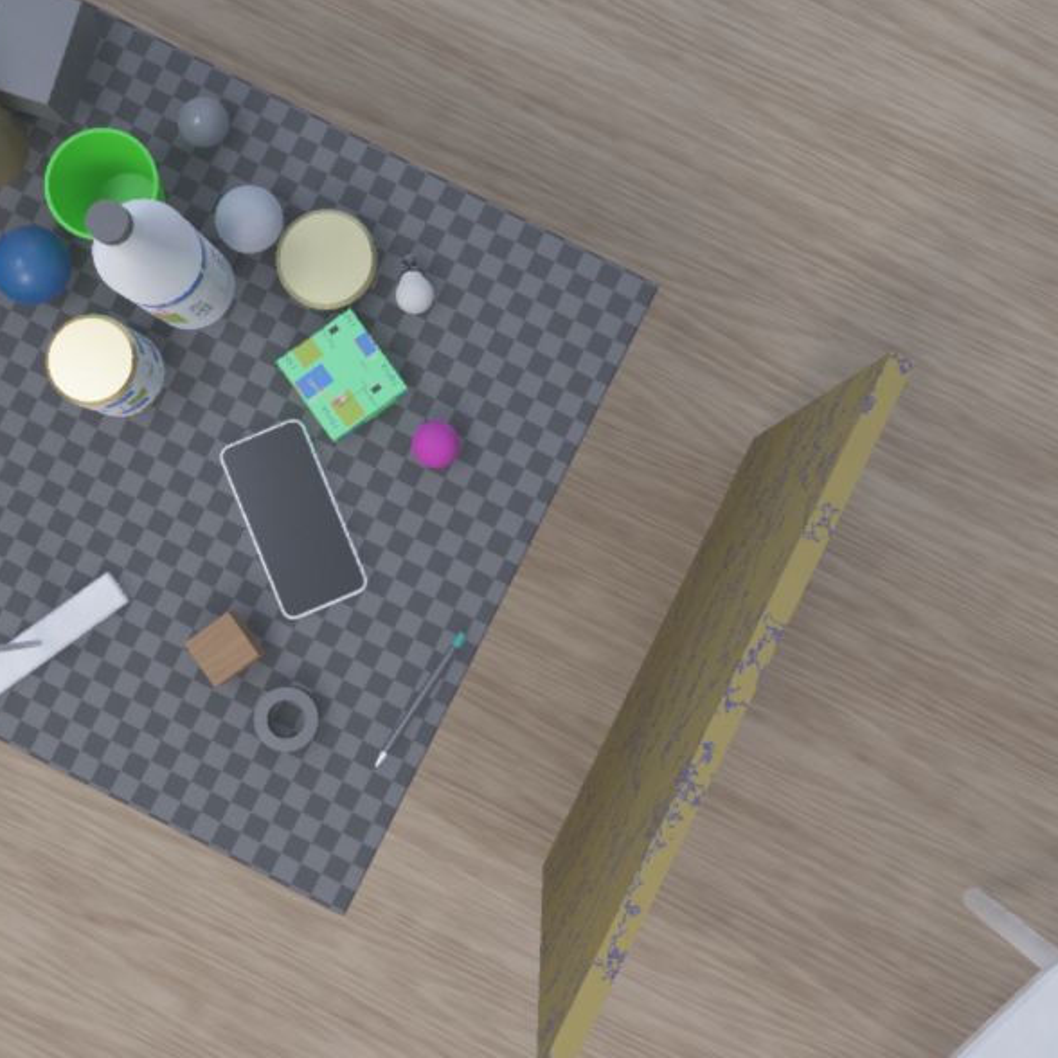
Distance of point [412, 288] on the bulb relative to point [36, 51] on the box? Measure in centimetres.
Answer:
Approximately 37 cm.
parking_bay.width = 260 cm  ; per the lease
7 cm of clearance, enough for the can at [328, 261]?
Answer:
no
